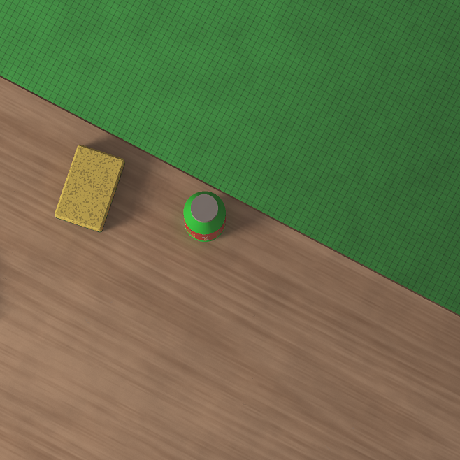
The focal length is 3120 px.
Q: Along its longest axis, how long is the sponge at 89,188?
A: 0.09 metres.
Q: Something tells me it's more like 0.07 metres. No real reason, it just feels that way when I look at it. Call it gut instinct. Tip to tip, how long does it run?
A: 0.09 metres.
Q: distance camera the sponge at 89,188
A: 3.52 metres.
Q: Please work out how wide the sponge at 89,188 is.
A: 0.06 metres.
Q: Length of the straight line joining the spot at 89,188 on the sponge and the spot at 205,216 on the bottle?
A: 0.18 metres.
